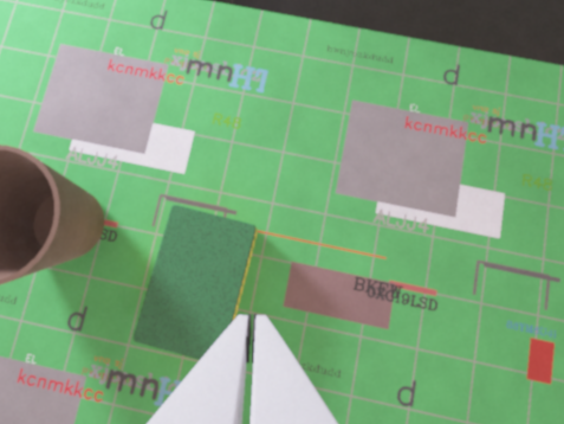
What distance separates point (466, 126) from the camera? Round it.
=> 31 centimeters
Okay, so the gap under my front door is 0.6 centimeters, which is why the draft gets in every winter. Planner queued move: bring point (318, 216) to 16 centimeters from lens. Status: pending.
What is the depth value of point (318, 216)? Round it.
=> 30 centimeters
